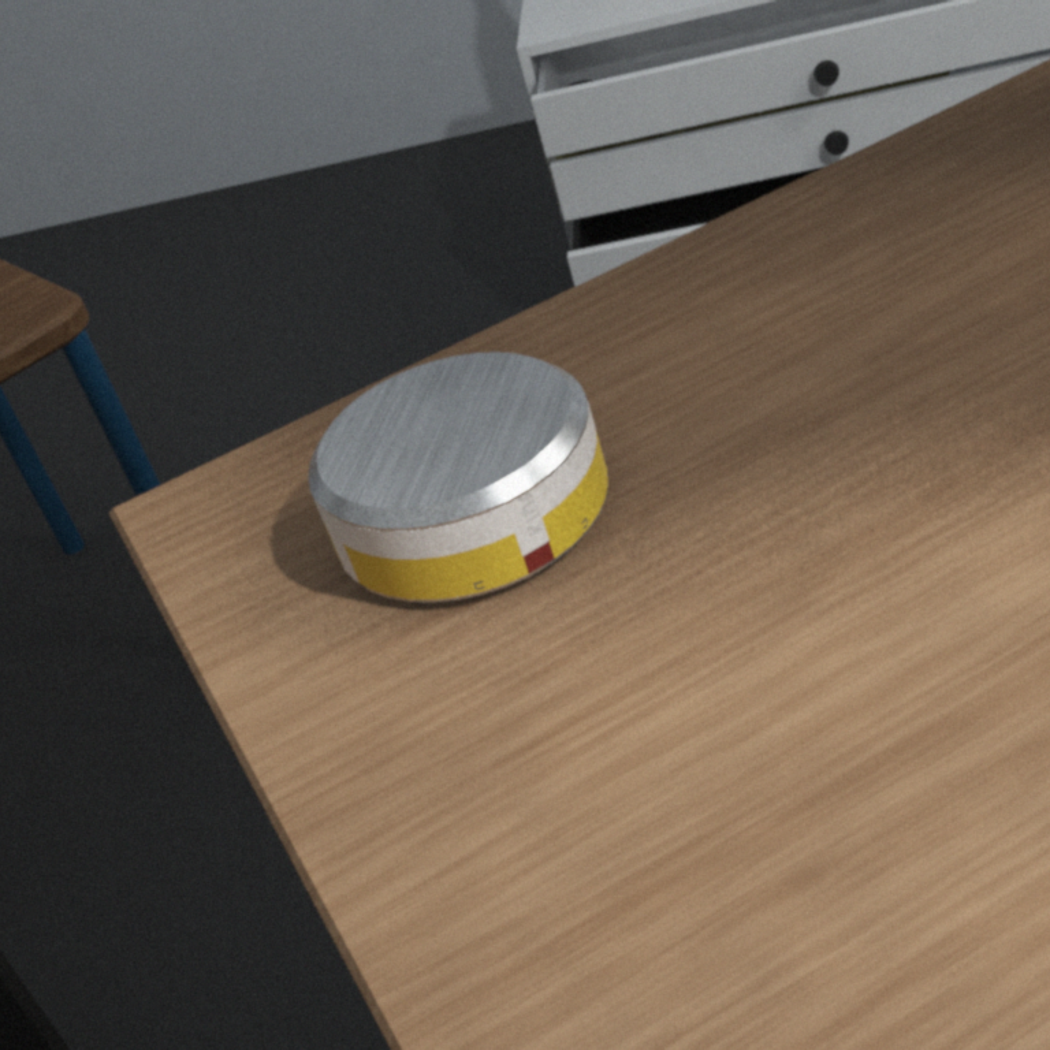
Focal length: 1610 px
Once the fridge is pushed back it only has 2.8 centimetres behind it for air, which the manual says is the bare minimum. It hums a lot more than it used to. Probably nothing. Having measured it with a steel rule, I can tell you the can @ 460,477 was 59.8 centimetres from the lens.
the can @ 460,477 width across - 10.9 centimetres
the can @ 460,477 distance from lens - 59.8 centimetres
